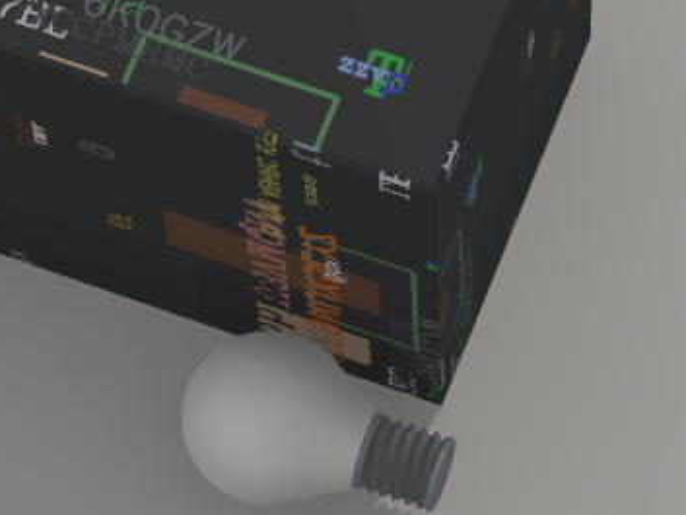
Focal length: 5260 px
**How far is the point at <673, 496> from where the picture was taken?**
0.779 m.

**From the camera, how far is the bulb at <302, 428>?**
0.76 m.

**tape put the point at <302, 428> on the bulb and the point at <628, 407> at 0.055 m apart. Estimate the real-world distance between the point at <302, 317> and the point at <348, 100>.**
0.062 m.

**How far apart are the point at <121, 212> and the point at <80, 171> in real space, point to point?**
0.012 m.

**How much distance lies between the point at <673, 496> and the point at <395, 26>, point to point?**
0.097 m.

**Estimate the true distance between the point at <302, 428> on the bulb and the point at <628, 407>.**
0.055 m.

